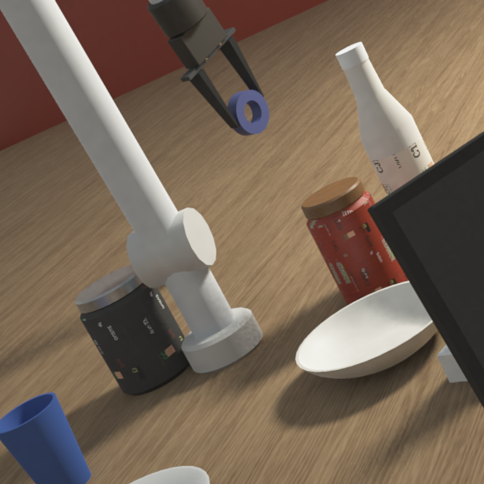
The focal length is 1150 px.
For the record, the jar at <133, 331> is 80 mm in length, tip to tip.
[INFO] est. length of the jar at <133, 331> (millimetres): 80
